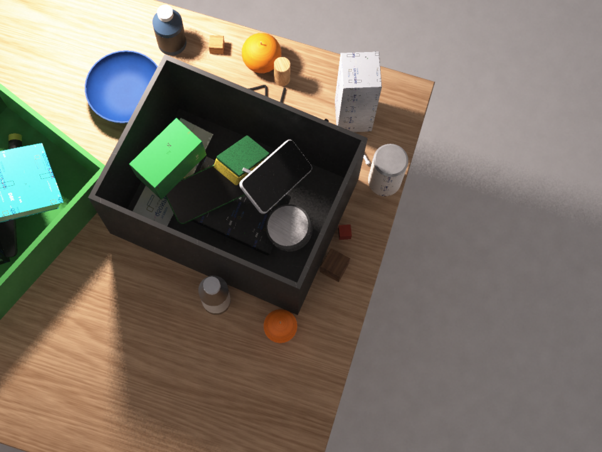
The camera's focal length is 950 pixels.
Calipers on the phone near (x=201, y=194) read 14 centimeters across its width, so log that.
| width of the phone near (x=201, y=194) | 14 centimeters |
